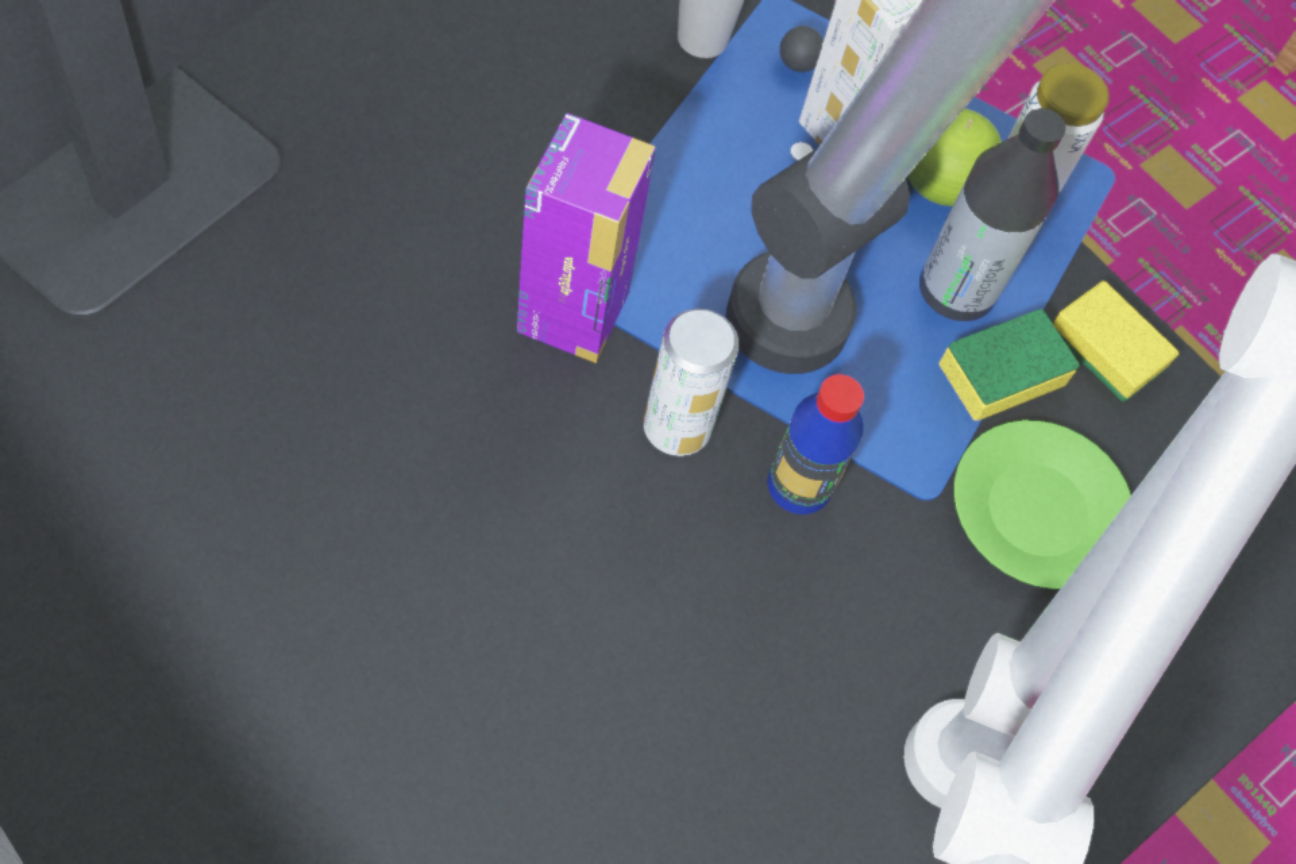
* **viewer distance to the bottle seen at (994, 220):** 1117 millimeters.
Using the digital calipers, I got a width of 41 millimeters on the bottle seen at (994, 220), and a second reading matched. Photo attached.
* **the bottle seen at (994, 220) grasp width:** 41 millimeters.
